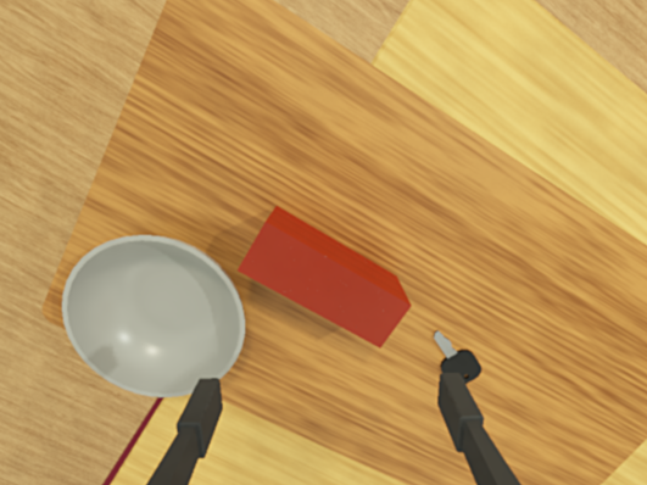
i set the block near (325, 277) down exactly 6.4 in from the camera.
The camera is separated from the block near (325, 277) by 6.4 in.
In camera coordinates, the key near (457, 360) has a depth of 8.4 in.
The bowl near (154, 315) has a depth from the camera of 8.1 in.
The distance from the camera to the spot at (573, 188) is 7.4 in.
